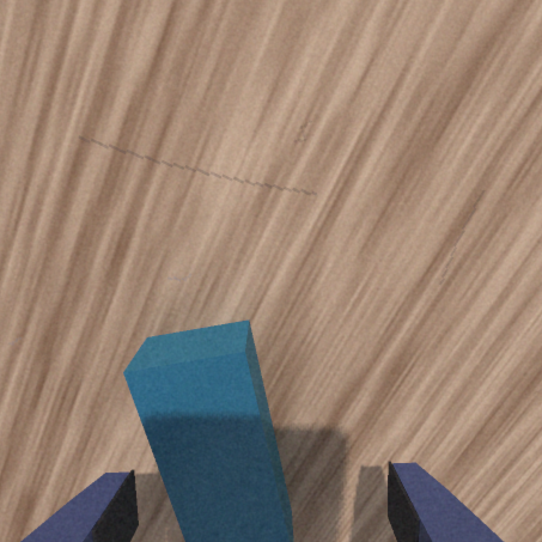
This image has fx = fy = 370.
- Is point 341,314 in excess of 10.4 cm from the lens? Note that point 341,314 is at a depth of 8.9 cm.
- nope
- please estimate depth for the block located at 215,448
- 8.2 cm
